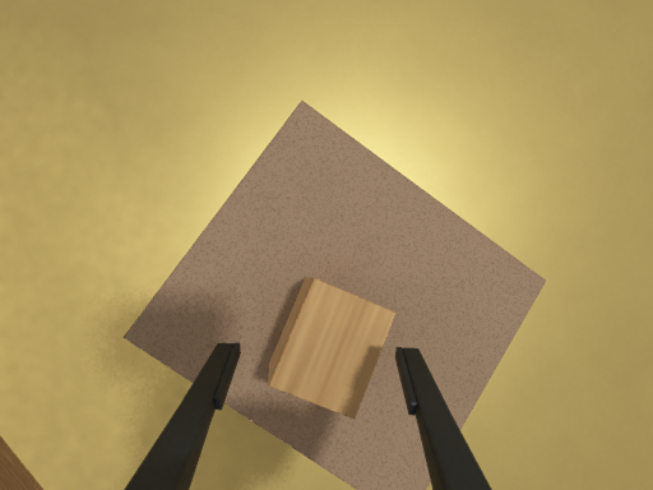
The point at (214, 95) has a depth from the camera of 252 millimeters.
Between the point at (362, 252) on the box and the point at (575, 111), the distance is 217 millimeters.
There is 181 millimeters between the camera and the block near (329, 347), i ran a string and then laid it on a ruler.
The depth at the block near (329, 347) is 181 millimeters.
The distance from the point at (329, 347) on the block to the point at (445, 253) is 106 millimeters.
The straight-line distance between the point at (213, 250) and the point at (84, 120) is 137 millimeters.
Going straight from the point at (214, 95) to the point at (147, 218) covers 101 millimeters.
